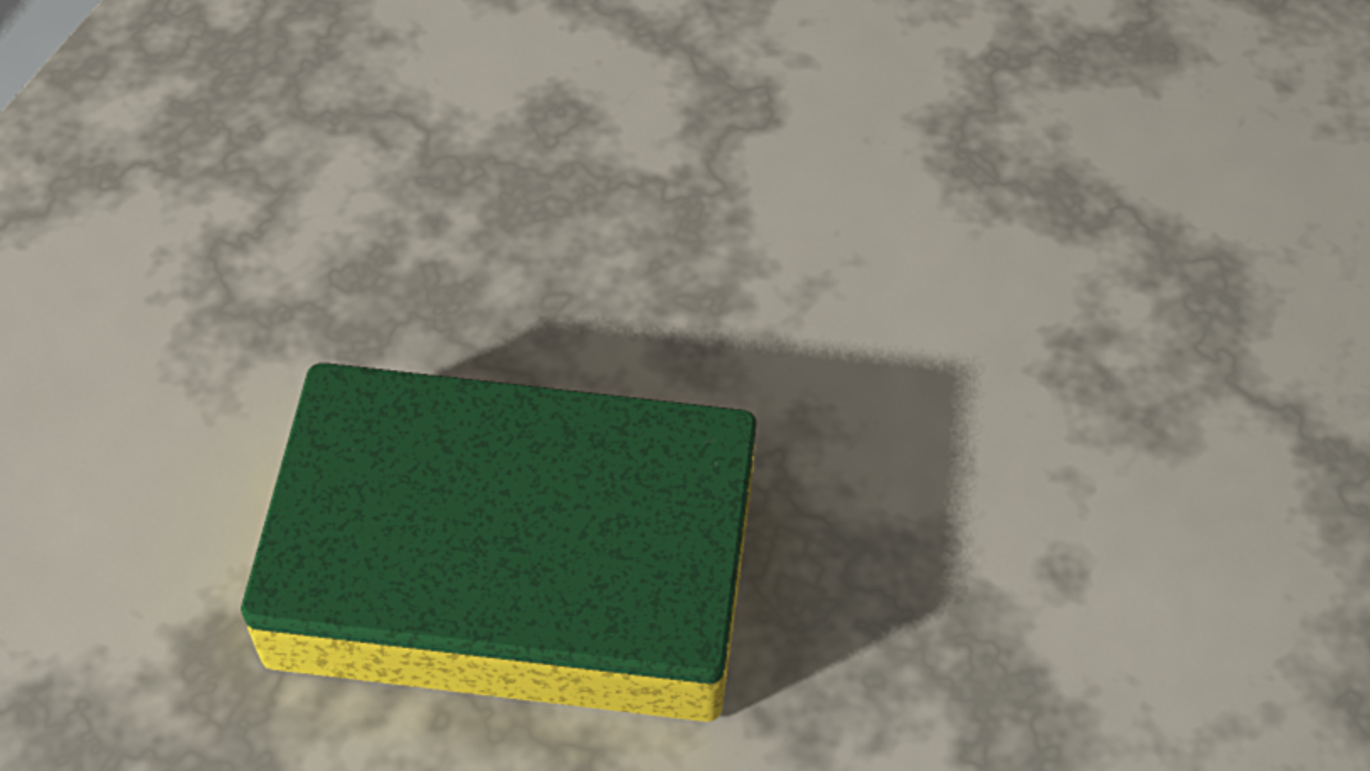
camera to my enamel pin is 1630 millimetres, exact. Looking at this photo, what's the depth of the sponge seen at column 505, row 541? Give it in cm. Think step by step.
Physical span ≈ 6.8 cm
Endpoints: (478, 694), (515, 385)
Span in the image = √((515 - 478)² + (694 - 385)²) = 311 px
Focal length ≈ 1900 px
Distance = focal length · physical span / span in the image = 1900 · 6.8 / 311 = 41.5 cm
